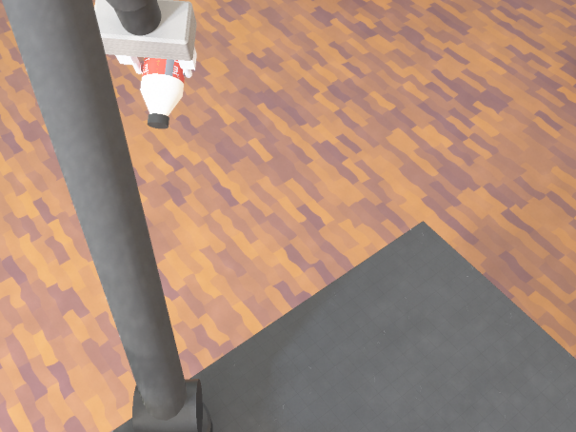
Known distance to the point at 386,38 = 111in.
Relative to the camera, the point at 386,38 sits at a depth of 111in.
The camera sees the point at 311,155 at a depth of 94.4in.
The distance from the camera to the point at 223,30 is 112.5in.
